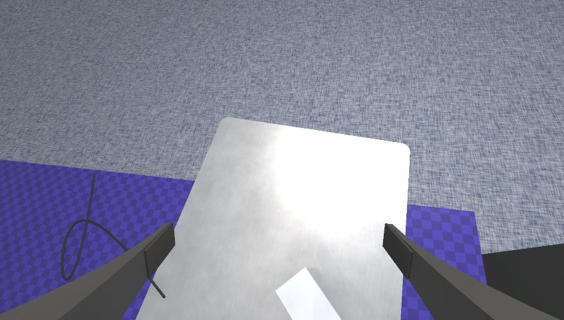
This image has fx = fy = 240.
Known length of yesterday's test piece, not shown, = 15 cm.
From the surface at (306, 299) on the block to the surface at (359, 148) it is 27.5 cm.
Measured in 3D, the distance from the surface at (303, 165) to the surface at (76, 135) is 188.2 cm.
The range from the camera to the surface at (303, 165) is 45.6 cm.
